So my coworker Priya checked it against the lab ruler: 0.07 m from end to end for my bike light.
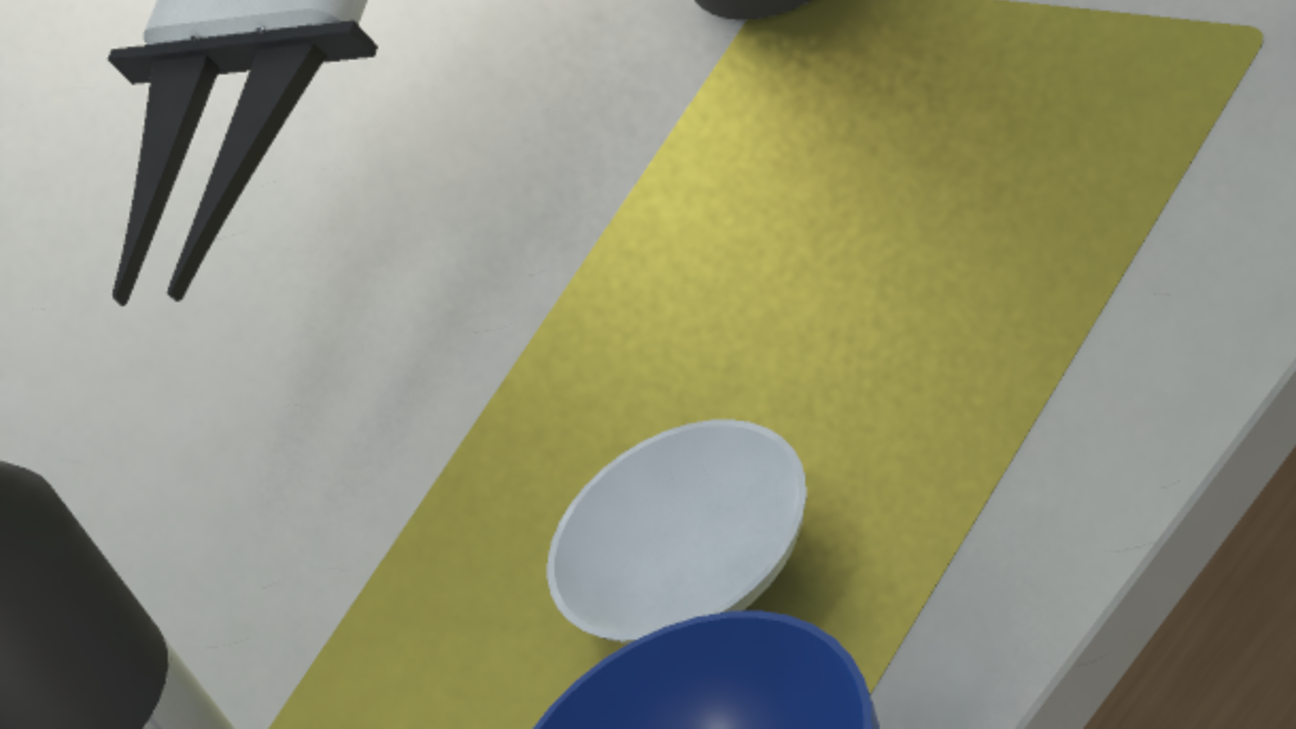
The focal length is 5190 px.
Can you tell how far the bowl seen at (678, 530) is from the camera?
Looks like 1.97 m.
